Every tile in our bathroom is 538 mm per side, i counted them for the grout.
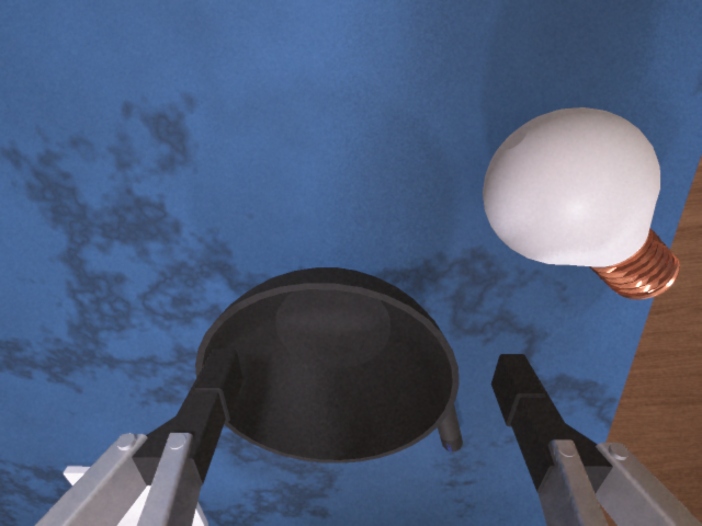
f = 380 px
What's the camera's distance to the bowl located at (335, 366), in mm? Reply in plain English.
It's roughly 228 mm from the lens.

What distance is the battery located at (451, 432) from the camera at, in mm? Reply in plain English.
It's about 244 mm away.

